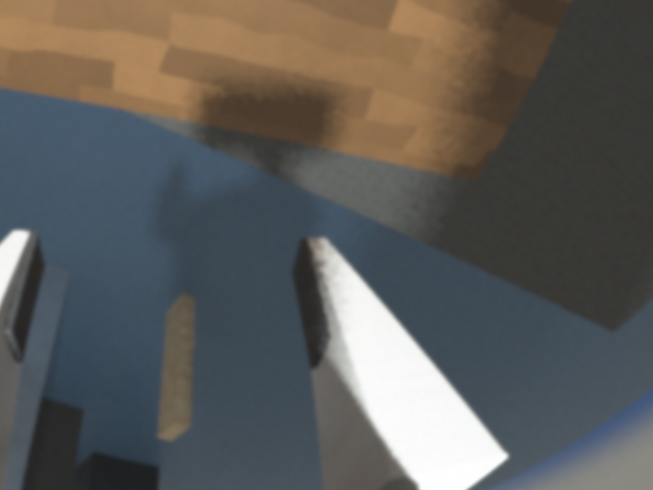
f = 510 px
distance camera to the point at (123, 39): 0.317 m
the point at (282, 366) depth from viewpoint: 2.139 m
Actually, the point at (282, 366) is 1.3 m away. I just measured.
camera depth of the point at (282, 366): 1.3 m
